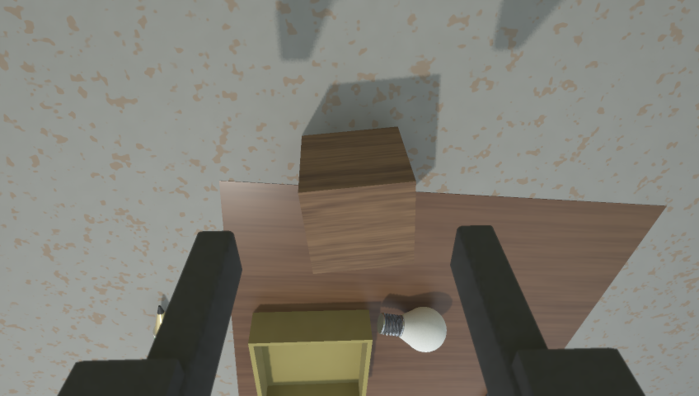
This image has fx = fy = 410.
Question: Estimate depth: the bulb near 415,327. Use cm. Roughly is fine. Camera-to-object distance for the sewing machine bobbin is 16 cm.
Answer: 26 cm

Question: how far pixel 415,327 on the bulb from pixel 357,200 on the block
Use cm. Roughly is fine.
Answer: 13 cm

